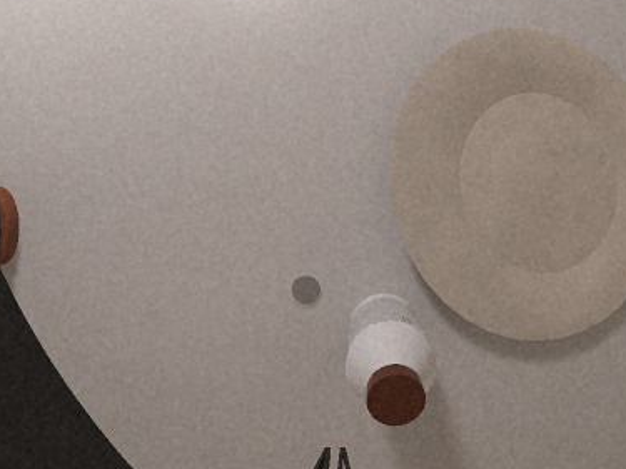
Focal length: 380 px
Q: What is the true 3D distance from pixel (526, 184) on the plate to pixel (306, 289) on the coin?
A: Around 7.7 inches
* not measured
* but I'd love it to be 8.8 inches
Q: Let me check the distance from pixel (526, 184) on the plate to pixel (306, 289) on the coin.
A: Around 7.7 inches
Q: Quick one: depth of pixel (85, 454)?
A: Around 53.3 inches
